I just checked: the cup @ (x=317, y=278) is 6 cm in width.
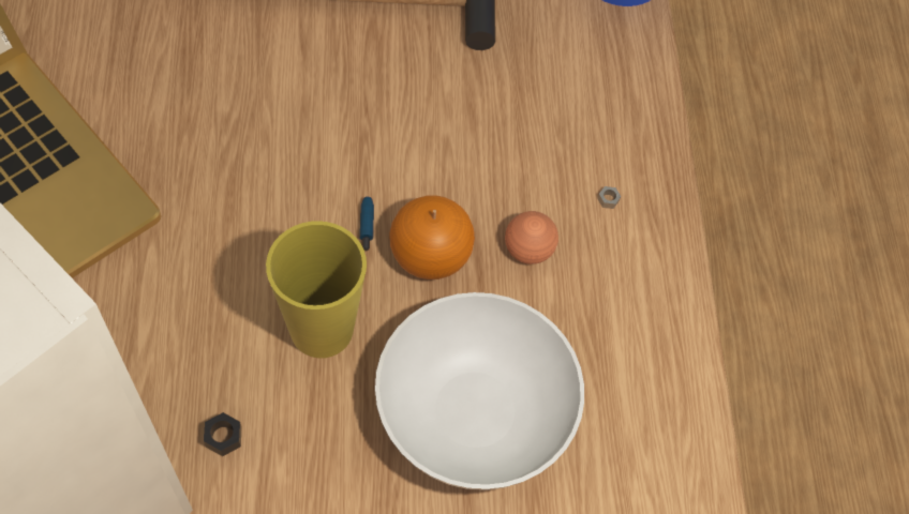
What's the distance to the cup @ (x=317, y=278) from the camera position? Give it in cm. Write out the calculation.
Real size ≈ 6.0 cm (your figure)
Edge pixels: (268, 279), (359, 297)
Size in the image = √((359 - 268)² + (297 - 279)²) = 93 px
Focal length ≈ 1170 px
Depth = focal length × real size / size in the image = 1170 × 6.0 / 93 = 75.5 cm
